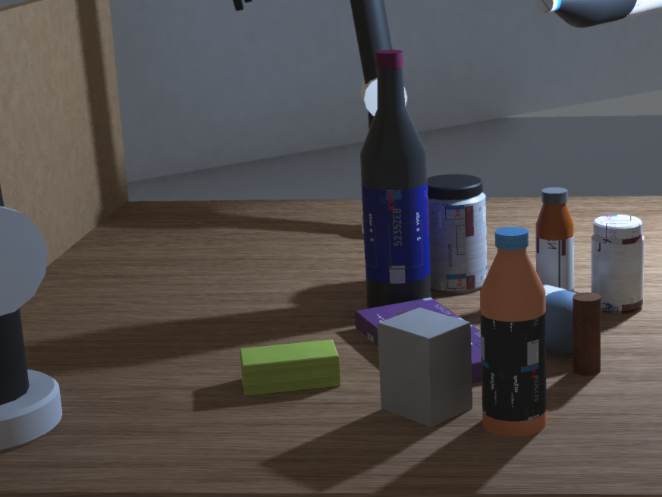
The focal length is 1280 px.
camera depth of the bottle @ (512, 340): 113.8 cm.
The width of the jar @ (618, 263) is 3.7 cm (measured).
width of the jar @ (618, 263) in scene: 3.7 cm.
